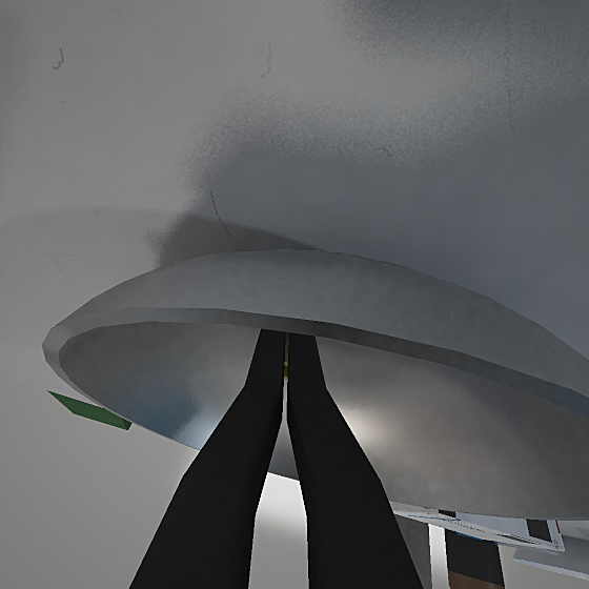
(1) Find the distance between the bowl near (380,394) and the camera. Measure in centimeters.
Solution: Approximately 12.6 cm.
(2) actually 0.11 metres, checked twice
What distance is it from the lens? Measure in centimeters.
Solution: The camera is 11 cm from the bowl near (380,394).
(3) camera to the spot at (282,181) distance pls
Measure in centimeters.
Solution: The camera is 5.4 cm from the spot at (282,181).
